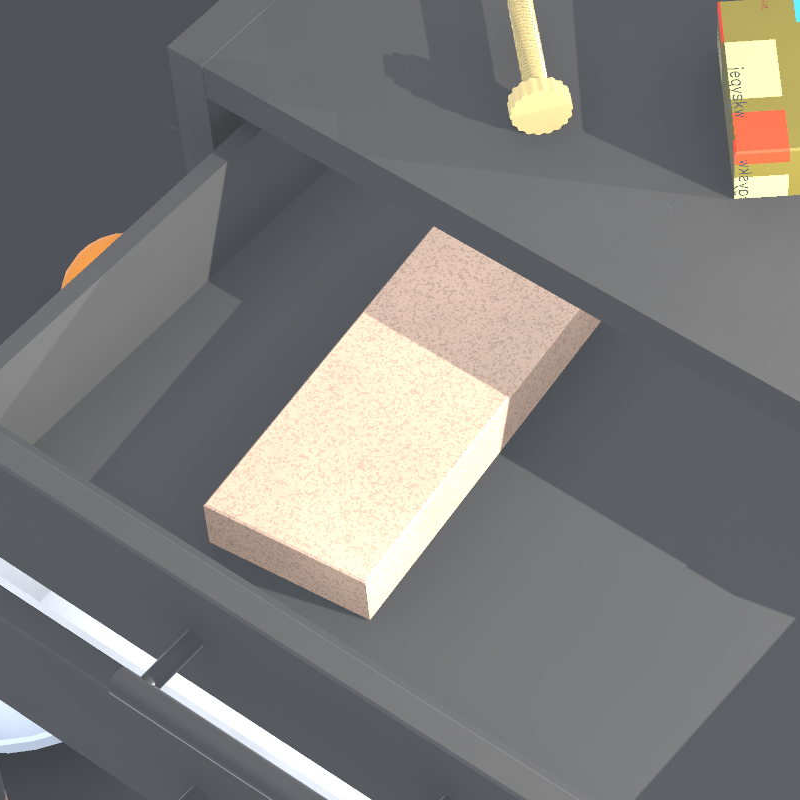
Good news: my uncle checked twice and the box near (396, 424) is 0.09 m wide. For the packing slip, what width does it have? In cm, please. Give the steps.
Physical size = 9.0 cm, as given
There's nothing to calculate: the width is 9.0 cm.
